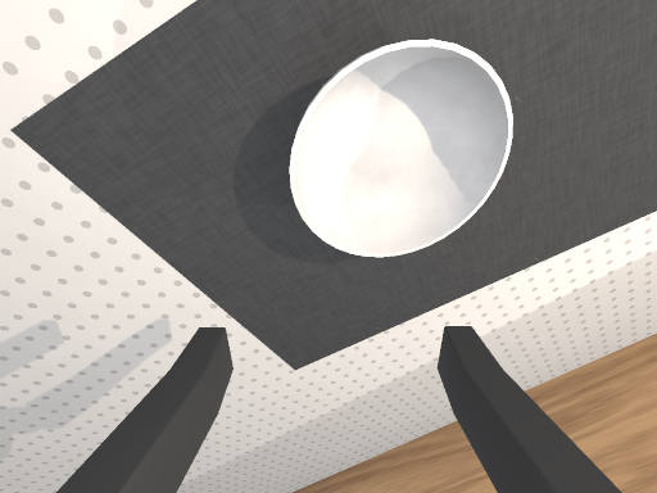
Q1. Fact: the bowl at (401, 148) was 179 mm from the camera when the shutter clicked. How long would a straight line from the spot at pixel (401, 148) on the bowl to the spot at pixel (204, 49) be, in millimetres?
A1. 102

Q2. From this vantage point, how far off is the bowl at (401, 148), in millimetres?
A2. 179

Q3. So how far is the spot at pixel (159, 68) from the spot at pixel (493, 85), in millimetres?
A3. 139

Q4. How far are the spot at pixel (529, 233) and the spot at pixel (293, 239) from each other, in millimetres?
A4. 166

